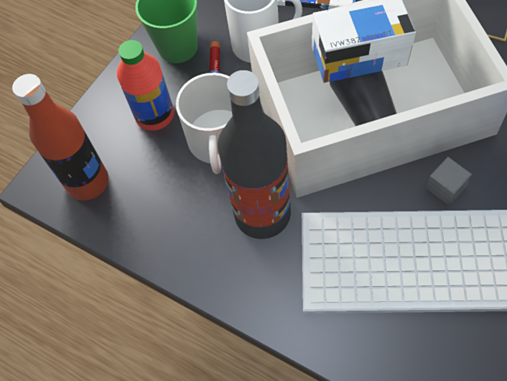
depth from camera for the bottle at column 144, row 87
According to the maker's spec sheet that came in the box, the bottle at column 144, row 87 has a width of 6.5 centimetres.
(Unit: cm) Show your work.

True span ≈ 6.5 cm (as stated)
Opposite edges: (122, 92), (163, 78)
Span in the image = √((163 - 122)² + (92 - 78)²) = 43 px
Focal length ≈ 670 px
Distance from the camera = focal length · true span / span in the image = 670 · 6.5 / 43 = 101.3 cm
